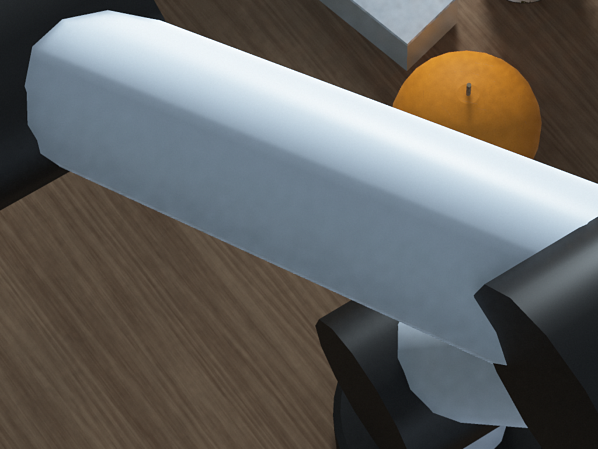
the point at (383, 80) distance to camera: 43.2 inches
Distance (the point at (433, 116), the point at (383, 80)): 3.8 inches
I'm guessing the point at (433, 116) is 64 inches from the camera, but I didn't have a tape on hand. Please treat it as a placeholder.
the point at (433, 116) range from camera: 39.6 inches
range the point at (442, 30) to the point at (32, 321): 11.4 inches
